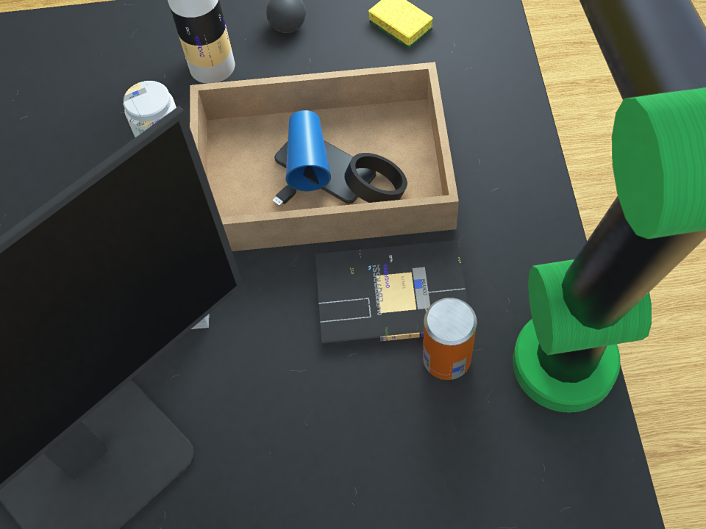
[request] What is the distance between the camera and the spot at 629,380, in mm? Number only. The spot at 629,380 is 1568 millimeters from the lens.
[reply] 1568
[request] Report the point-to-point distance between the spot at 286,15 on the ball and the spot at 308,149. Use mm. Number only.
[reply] 242
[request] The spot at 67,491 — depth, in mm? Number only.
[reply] 961
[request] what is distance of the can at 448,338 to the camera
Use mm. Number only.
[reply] 922
